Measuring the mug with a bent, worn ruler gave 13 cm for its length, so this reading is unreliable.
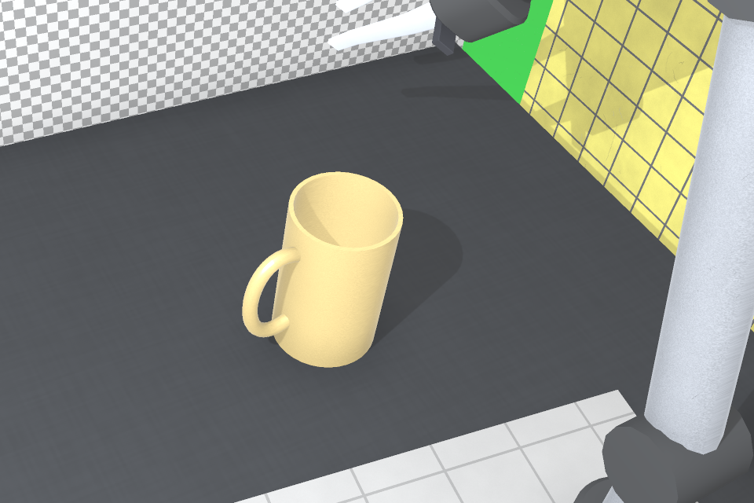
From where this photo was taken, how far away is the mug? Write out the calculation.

Physical span ≈ 13.3 cm
Opposite edges: (298, 359), (345, 172)
Span in pixels = √((345 − 298)² + (359 − 172)²) = 193 px
Focal length ≈ 1080 px
Distance from the camera = focal length × physical span ÷ span in pixels = 1080 × 13.3 ÷ 193 = 74.4 cm
